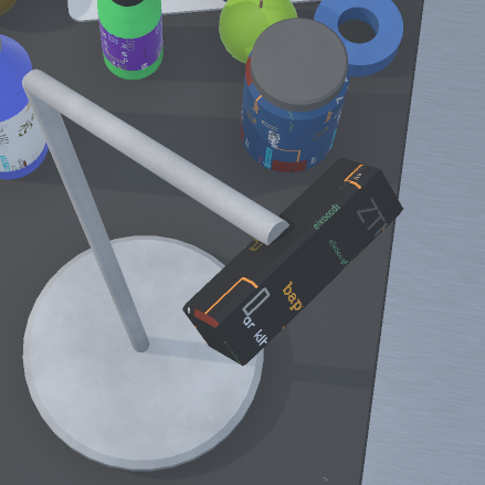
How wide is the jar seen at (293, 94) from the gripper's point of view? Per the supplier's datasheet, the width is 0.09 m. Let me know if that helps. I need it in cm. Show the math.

Physical span = 9.0 cm (given)
So the width is 9.0 cm.
